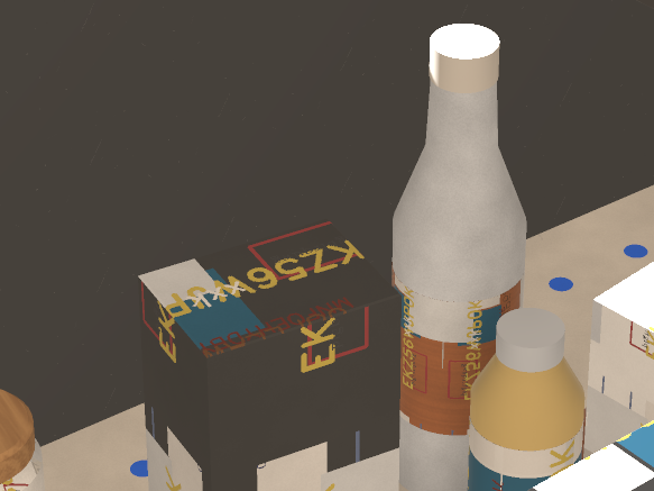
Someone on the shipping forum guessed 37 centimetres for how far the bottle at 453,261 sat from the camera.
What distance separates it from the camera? around 124.4 centimetres
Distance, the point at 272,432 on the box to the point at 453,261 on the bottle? around 12.2 centimetres
